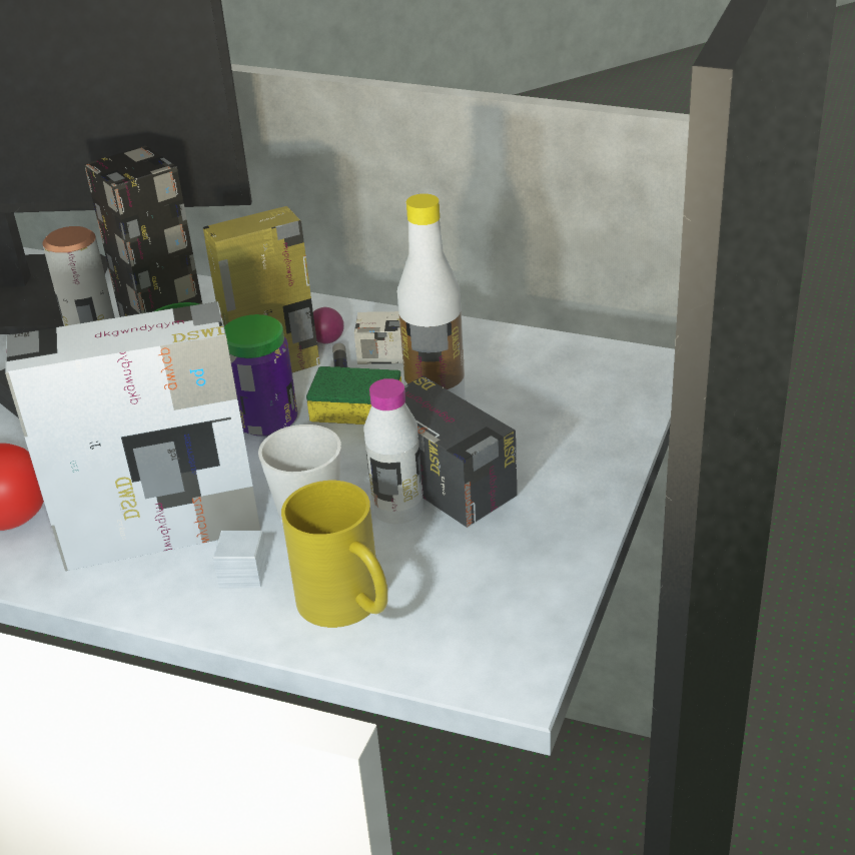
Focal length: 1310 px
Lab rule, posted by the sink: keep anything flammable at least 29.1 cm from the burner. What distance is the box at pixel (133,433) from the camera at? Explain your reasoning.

Actual span ≈ 16.9 cm
Edge pixels: (30, 454), (239, 416)
Apparent span = √((239 − 30)² + (454 − 416)²) = 212 px
Distance from the camera = focal length × actual span ÷ apparent span = 1310 × 16.9 ÷ 212 = 104.4 cm
